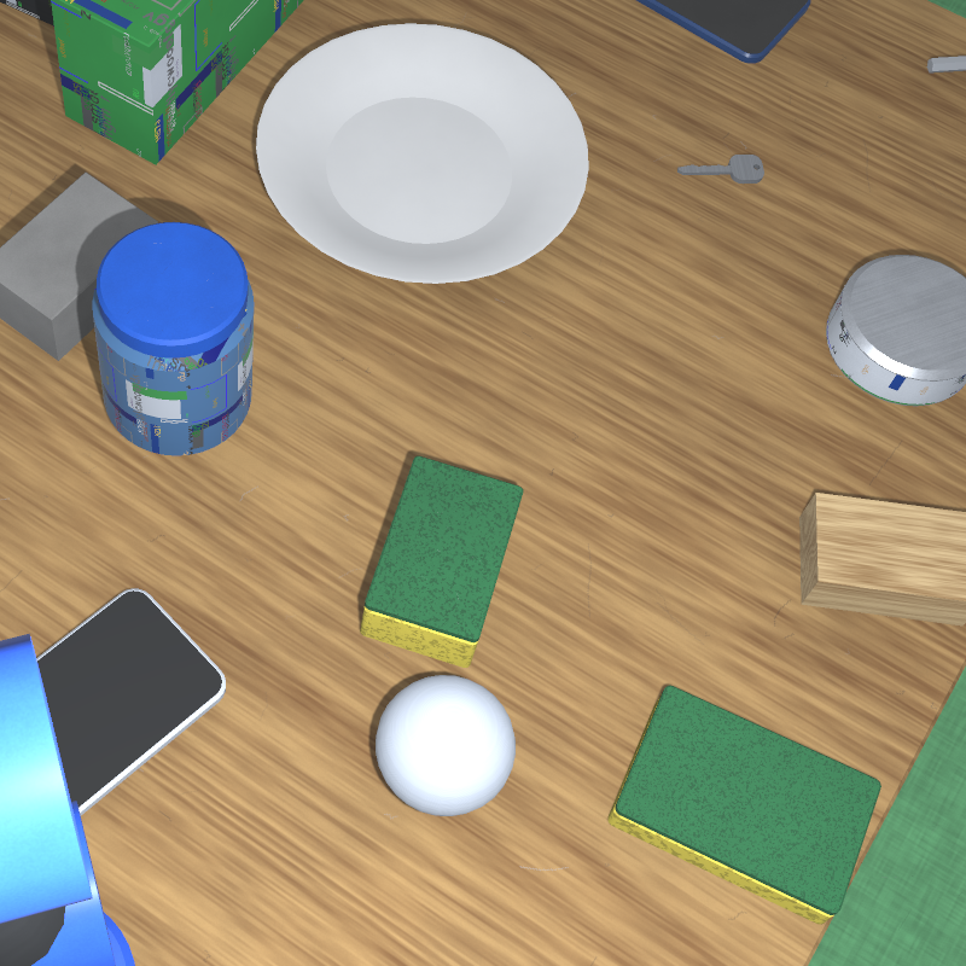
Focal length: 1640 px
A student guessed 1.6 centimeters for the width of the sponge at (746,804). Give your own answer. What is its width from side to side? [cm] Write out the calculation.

Distance from the camera ≈ 78.9 cm
Edge pixels: (716, 875), (780, 735)
Apparent size = √((780 − 716)² + (875 − 735)²) = 154 px
Physical size = distance from the camera × apparent size ÷ focal length = 78.9 × 154 ÷ 1640 = 7.4 cm
